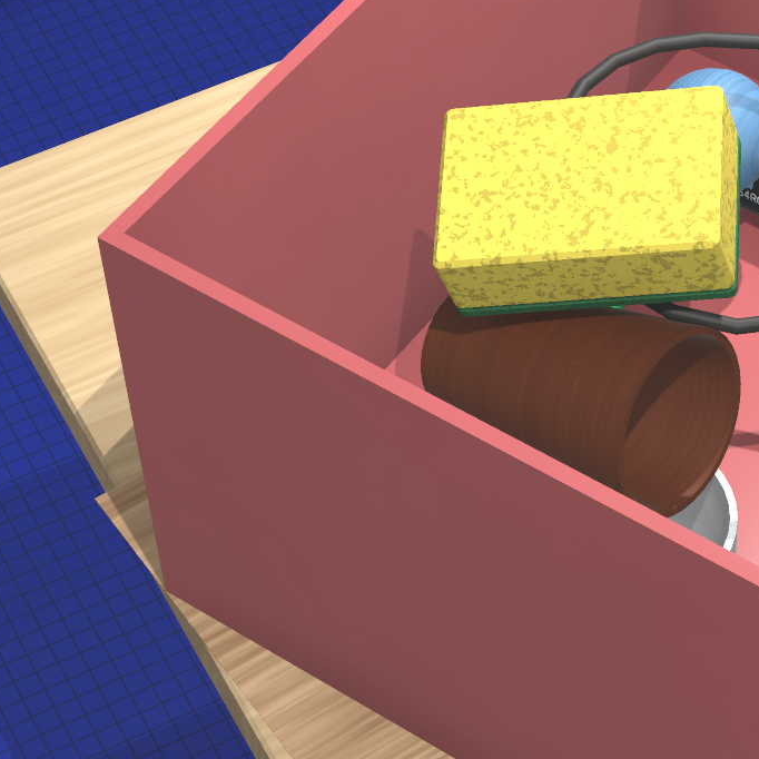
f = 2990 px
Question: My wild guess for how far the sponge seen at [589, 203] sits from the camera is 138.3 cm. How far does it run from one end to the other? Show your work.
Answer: Distance ≈ 112.8 cm
Endpoints: (436, 212), (739, 190)
Apparent span = sqrt((739 - 436)^2 + (212 - 190)^2) = 304 px
Real span = distance * apparent span / focal length = 112.8 * 304 / 2990 = 11.5 cm
